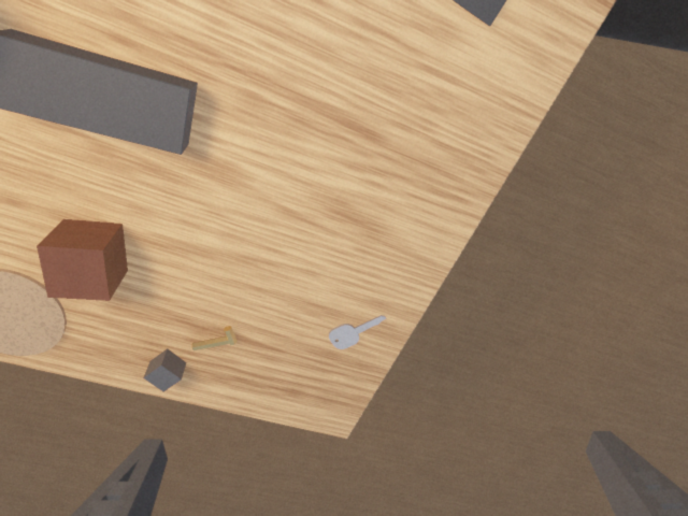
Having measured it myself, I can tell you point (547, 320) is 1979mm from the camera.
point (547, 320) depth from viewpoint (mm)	1979
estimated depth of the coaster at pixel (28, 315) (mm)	530
